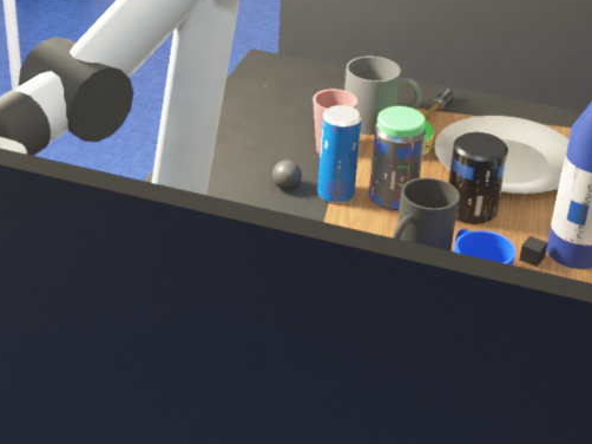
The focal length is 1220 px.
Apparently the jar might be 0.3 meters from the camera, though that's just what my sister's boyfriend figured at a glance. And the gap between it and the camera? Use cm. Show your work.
Physical size ~ 14.5 cm
Edge pixels: (390, 209), (403, 106)
Size in pixels = sqrt((403 - 390)**2 + (209 - 106)**2) = 104 px
Depth = focal length * physical size / size in pixels = 1220 * 14.5 / 104 = 170.1 cm
